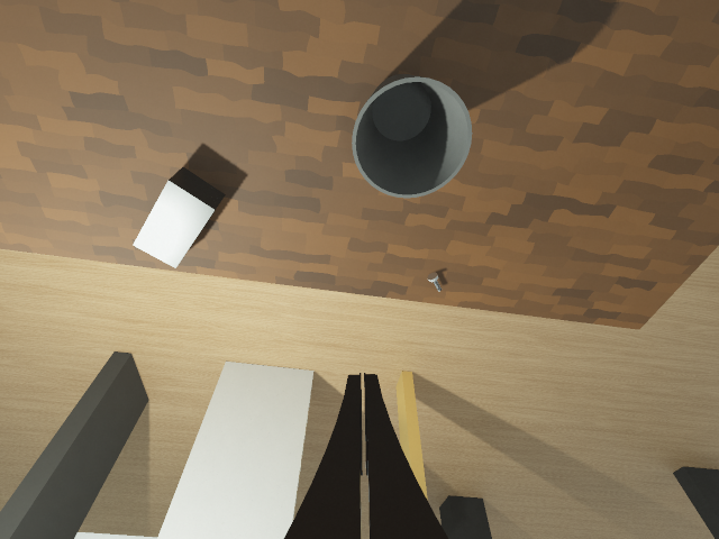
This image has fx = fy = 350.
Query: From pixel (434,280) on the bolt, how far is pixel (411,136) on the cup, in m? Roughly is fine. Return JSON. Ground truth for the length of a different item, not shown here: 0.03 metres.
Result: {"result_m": 0.19}
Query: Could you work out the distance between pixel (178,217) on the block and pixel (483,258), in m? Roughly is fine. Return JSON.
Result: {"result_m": 0.37}
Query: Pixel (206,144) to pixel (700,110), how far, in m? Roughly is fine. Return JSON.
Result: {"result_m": 0.5}
